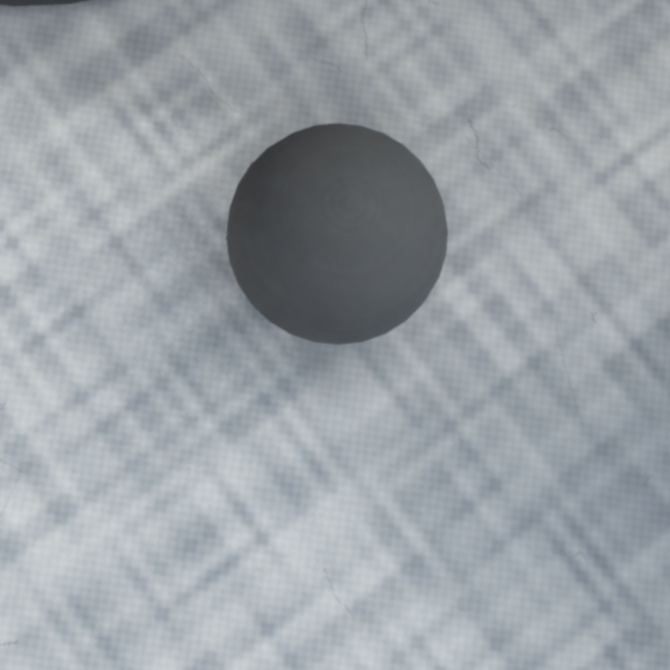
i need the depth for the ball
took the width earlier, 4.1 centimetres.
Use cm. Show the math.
Physical size ≈ 4.1 cm, as given
Edge pixels: (259, 156), (415, 311)
Size in pixels = √((415 - 259)² + (311 - 156)²) = 220 px
Focal length ≈ 1670 px
Distance = focal length · physical size / size in pixels = 1670 · 4.1 / 220 = 31.1 cm
